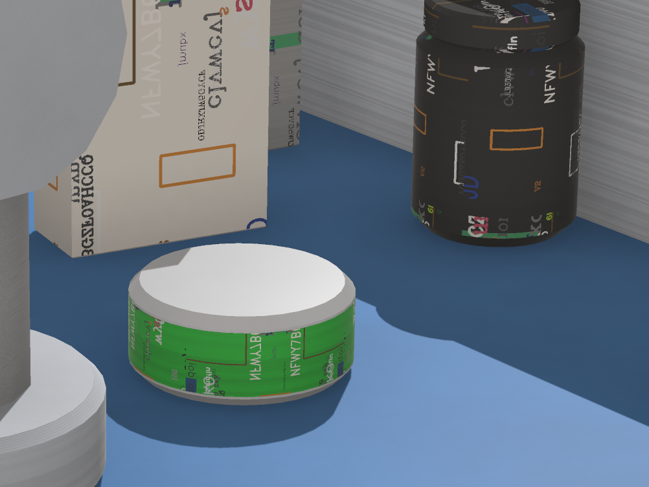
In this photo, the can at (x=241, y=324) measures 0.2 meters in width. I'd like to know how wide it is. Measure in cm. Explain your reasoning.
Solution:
Real size = 20.0 cm (given)
So the width is 20.0 cm.
